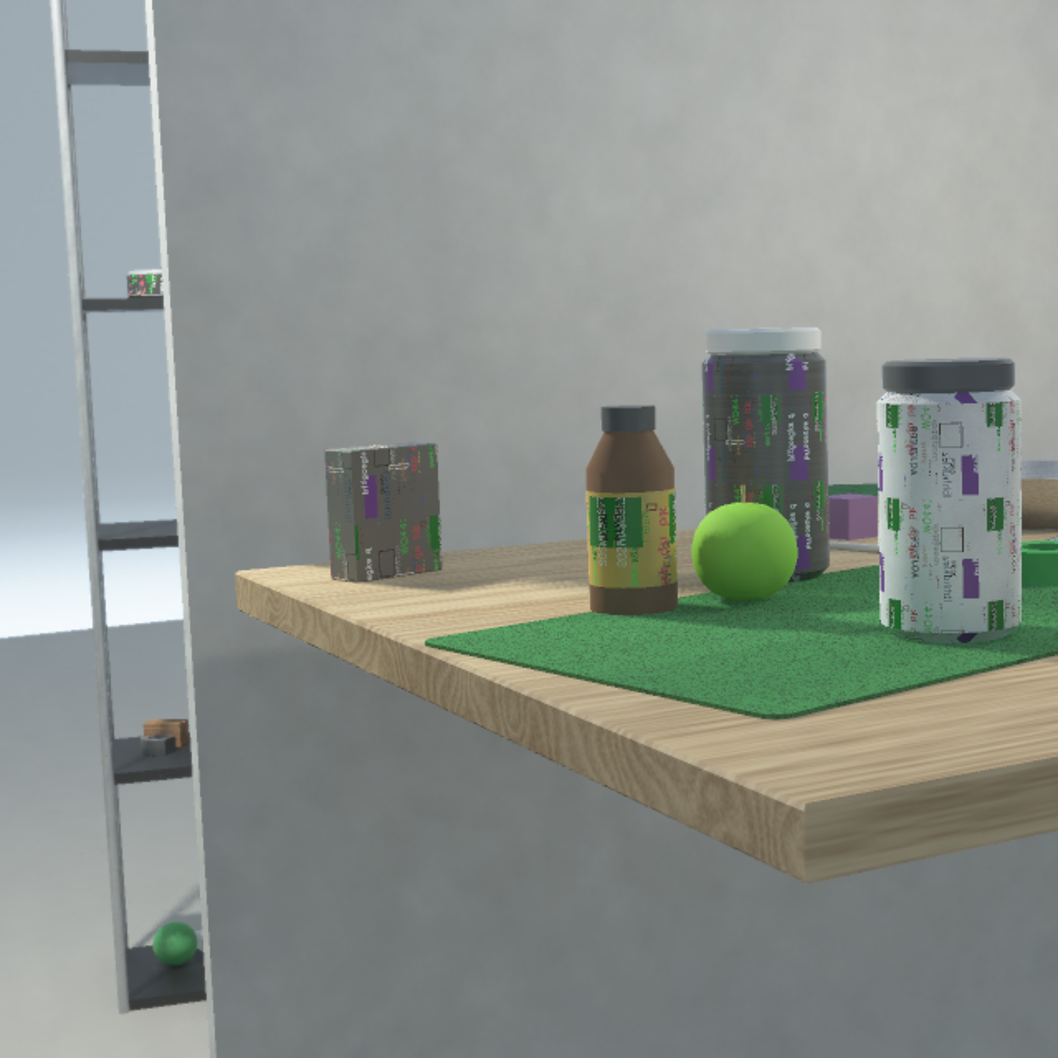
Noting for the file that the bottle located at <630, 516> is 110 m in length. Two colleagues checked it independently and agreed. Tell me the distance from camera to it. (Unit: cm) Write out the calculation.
110 m can't be right, so I'll go by the picture.
Actual span ≈ 11.4 cm
Endpoints: (627, 405), (634, 613)
Span in the image = √((634 - 627)² + (613 - 405)²) = 208 px
Focal length ≈ 1760 px
Distance from the camera = focal length · actual span / span in the image = 1760 · 11.4 / 208 = 96.5 cm
